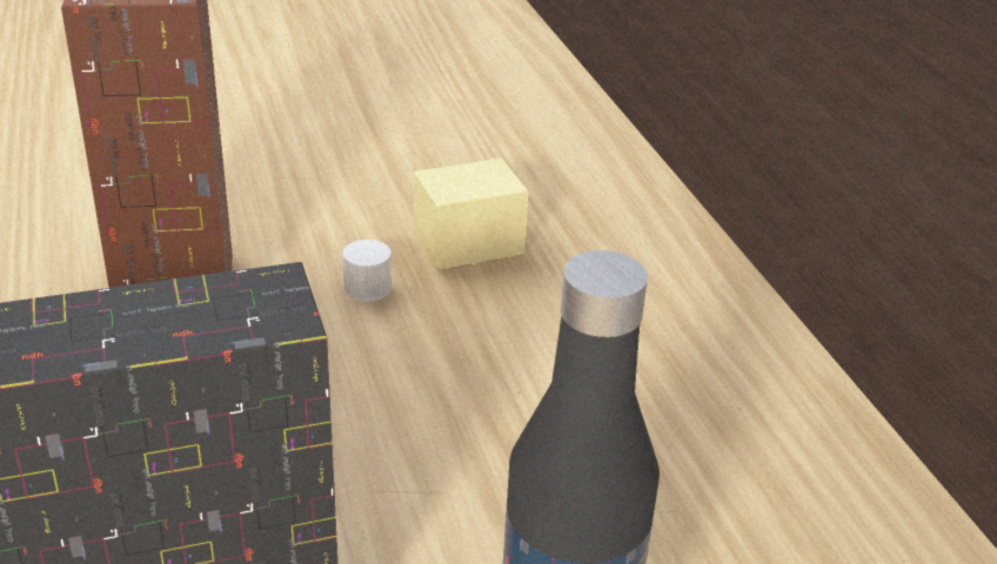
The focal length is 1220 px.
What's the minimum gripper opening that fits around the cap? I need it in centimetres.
3.1 centimeters.
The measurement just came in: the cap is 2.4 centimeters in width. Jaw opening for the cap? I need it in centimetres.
2.4 centimeters.
